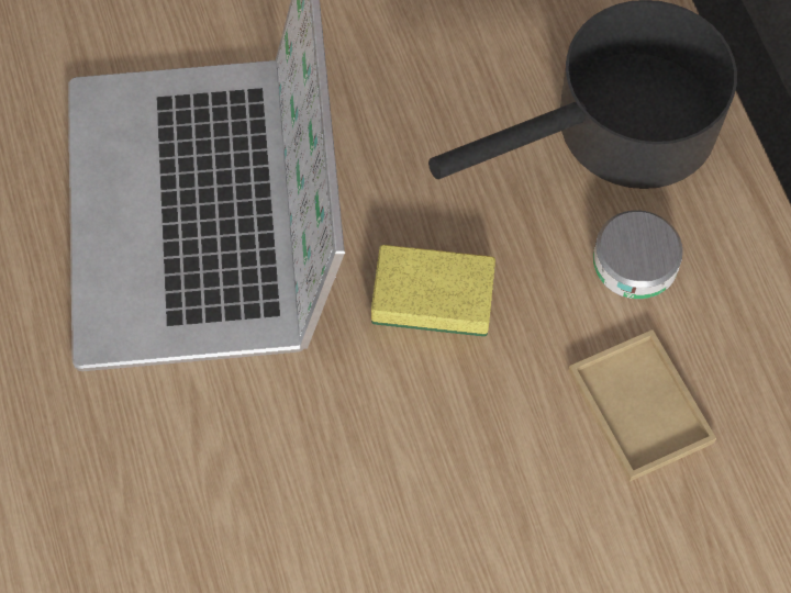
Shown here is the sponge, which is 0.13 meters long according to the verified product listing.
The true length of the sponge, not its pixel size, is 0.13 meters.
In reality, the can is 0.09 meters wide.
